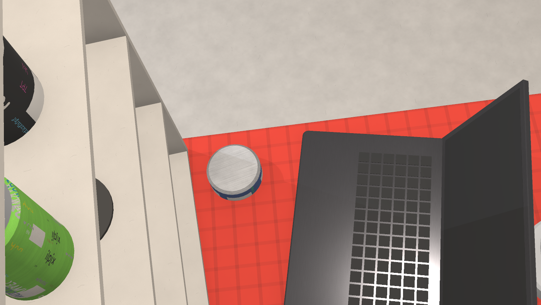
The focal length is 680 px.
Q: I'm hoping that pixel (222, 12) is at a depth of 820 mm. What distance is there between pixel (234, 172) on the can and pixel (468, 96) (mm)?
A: 1068
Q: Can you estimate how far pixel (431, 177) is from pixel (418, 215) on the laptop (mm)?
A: 65
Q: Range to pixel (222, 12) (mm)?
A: 2125
